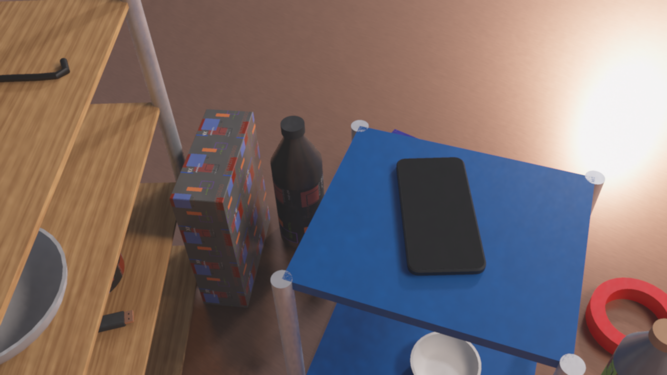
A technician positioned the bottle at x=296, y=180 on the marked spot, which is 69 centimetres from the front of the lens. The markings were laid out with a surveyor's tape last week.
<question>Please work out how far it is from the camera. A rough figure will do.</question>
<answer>That's 69 centimetres.</answer>
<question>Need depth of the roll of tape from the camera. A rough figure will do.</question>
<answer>71 centimetres.</answer>
